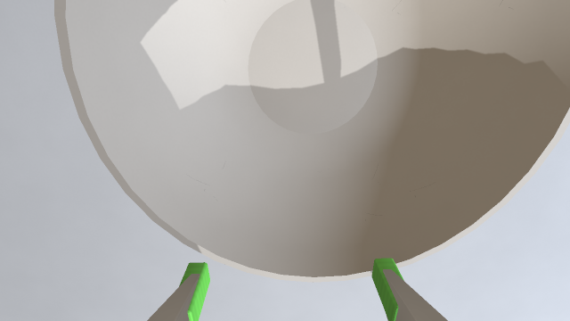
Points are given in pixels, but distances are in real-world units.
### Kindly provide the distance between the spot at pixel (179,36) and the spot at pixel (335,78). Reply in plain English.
They're about 0.08 m apart.

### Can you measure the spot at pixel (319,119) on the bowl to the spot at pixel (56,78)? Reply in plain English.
About 0.14 m.

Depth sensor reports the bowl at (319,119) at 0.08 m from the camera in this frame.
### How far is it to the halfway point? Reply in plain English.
That comes to 0.04 m.

